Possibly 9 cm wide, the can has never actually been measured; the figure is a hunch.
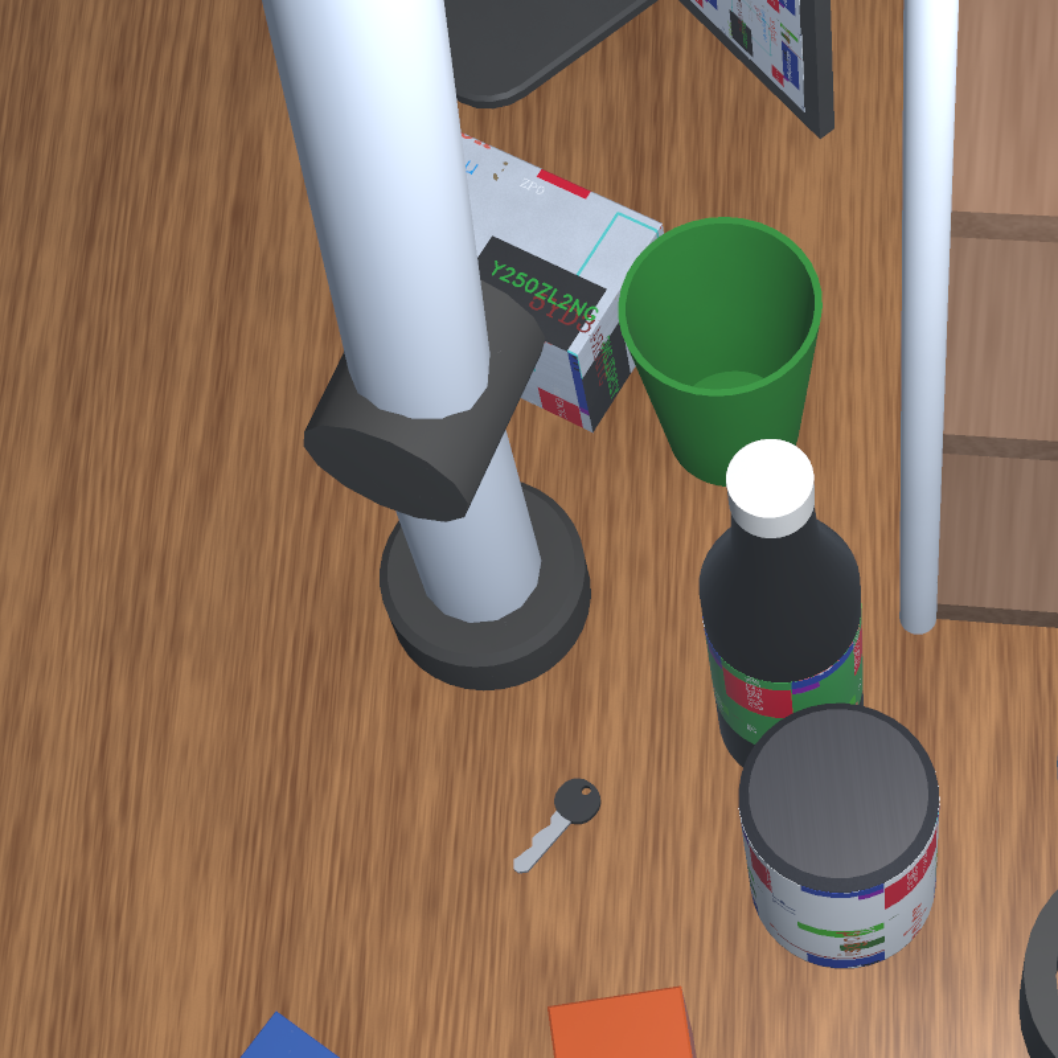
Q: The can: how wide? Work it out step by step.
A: Distance from the camera ≈ 106.6 cm
Edges: (743, 836), (936, 836)
Size in pixels = 936 − 743 = 193 px
Focal length ≈ 2900 px
Real size = distance from the camera × size in pixels / focal length = 106.6 × 193 / 2900 = 7.1 cm
